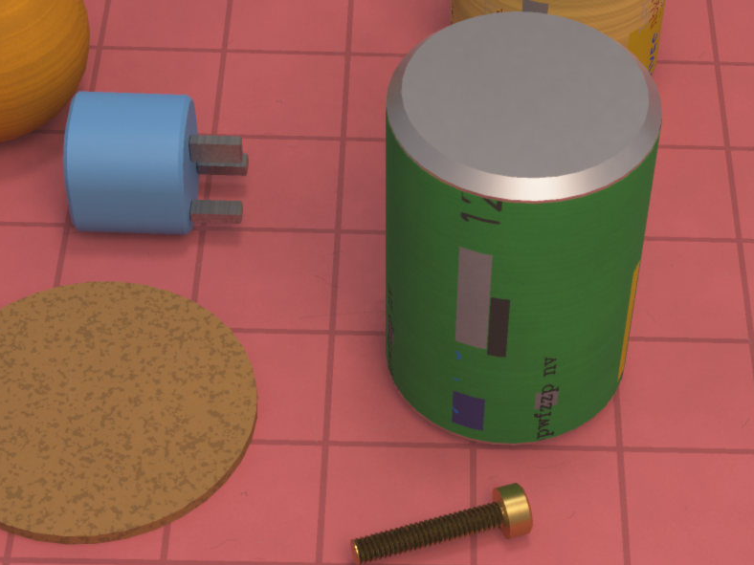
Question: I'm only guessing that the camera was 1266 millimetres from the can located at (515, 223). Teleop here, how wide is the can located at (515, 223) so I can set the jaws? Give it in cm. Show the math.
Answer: Distance from the camera ≈ 52.6 cm
Endpoints: (386, 228), (645, 228)
Size in pixels = 645 - 386 = 259 px
Focal length ≈ 1910 px
Physical size = distance from the camera · size in pixels / focal length = 52.6 · 259 / 1910 = 7.1 cm
